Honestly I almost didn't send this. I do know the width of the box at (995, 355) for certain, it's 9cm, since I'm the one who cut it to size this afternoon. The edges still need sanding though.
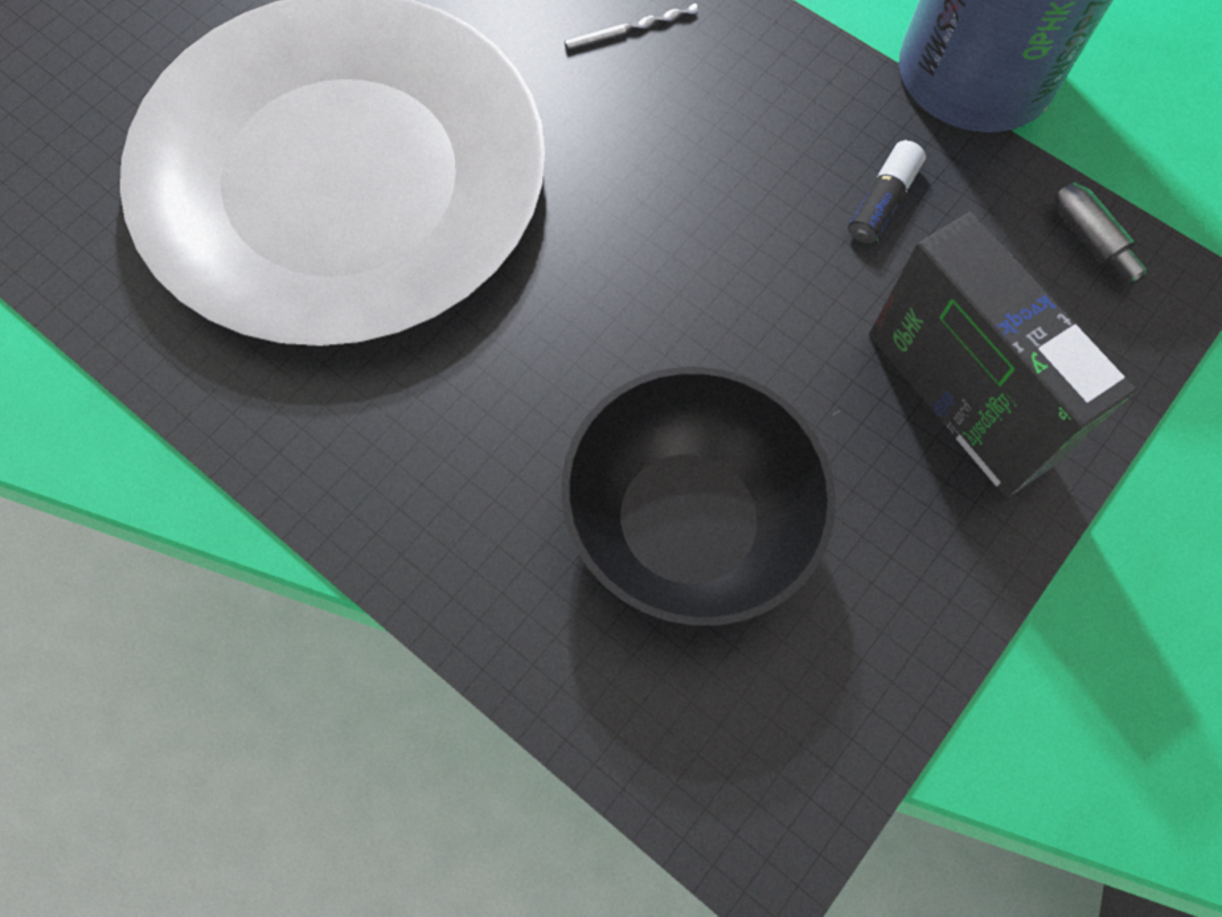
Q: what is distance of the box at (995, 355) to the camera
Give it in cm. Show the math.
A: True size ≈ 9.0 cm (your figure)
Endpoints: (907, 263), (1074, 447)
Size in the image = √((1074 - 907)² + (447 - 263)²) = 248 px
Focal length ≈ 1190 px
Depth = focal length · true size / size in the image = 1190 · 9.0 / 248 = 43.2 cm
